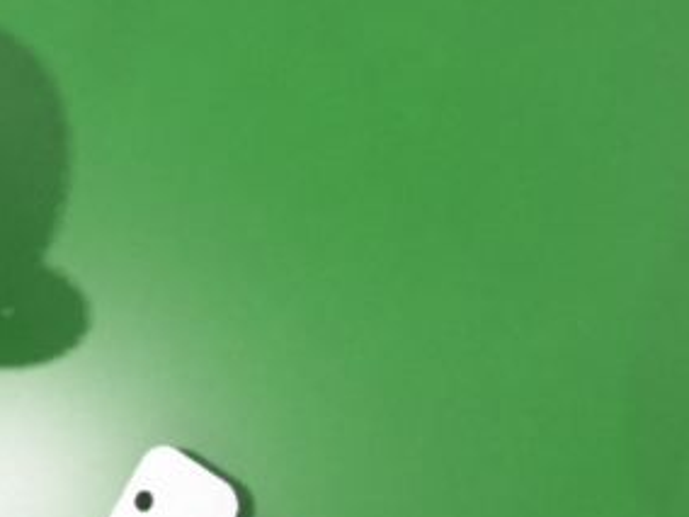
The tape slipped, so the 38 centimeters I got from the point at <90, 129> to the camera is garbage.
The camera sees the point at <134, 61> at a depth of 20 centimeters.
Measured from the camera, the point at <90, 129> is 19.9 centimeters away.
